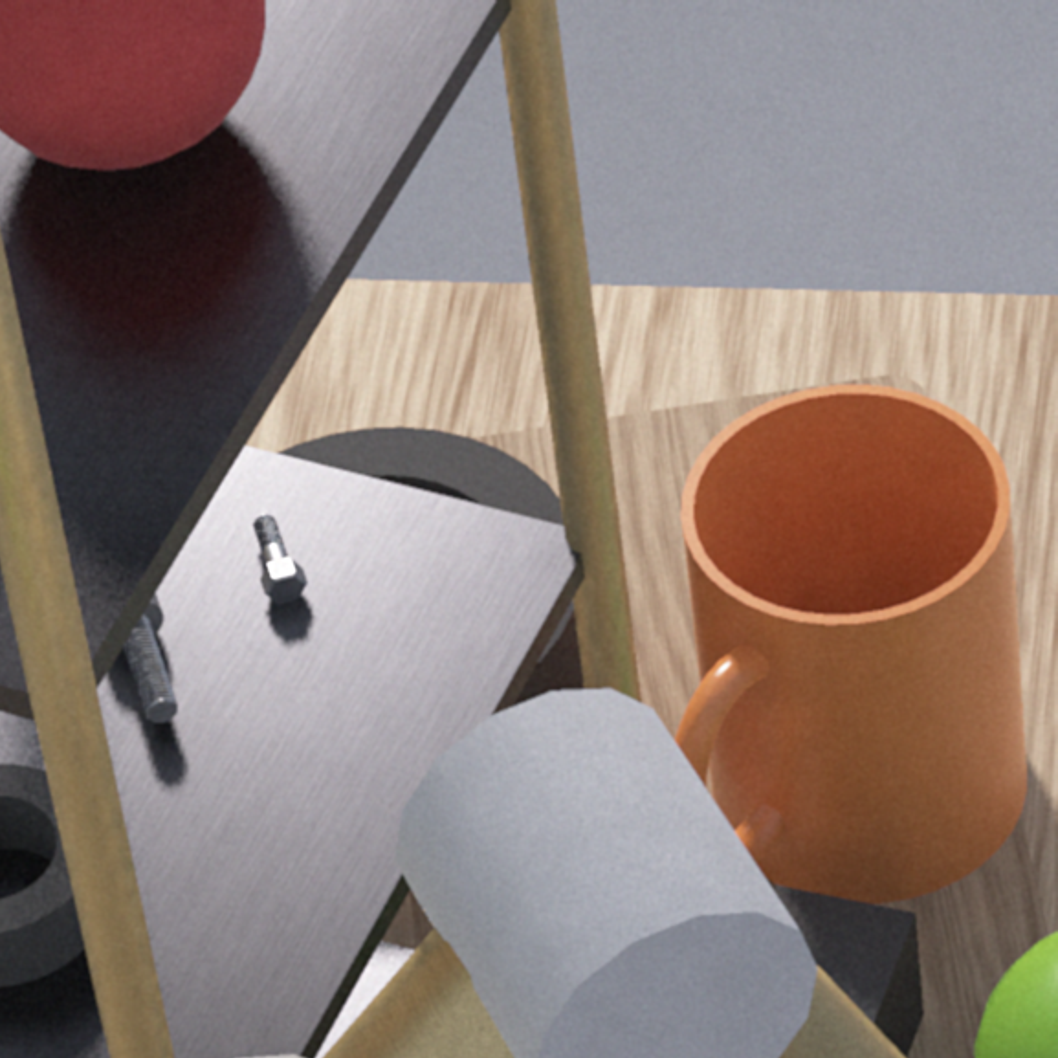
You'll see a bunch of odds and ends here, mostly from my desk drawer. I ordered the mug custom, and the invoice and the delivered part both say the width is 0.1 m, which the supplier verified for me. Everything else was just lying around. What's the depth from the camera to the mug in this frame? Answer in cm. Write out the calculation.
Real size = 10.0 cm, as given
Edge pixels: (698, 653), (1018, 635)
Size in pixels = sqrt((1018 - 698)**2 + (653 - 635)**2) = 321 px
Focal length ~ 6740 px
Distance from the camera = focal length * real size / size in pixels = 6740 * 10.0 / 321 = 210.0 cm
